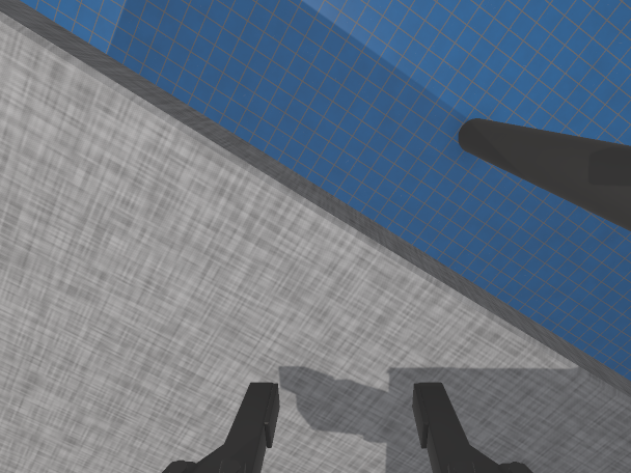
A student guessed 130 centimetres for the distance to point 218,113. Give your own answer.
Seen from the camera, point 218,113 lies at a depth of 104.2 centimetres.
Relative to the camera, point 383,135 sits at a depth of 102.3 centimetres.
